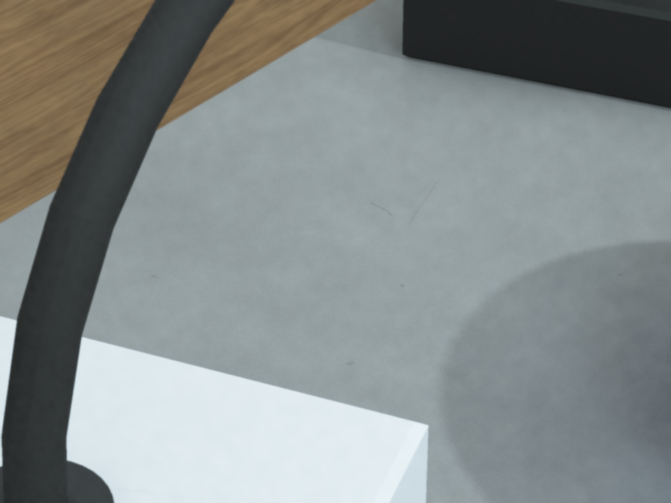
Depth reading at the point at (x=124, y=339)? About 0.546 metres.
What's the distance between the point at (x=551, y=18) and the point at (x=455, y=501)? About 0.212 metres.
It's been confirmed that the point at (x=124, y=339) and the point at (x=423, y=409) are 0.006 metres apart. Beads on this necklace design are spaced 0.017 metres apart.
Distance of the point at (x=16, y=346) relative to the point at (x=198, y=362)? About 0.245 metres.
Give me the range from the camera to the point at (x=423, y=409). About 0.521 metres.
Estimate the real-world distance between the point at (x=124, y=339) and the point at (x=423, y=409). 0.006 metres can't be right. It looks like about 0.093 metres.
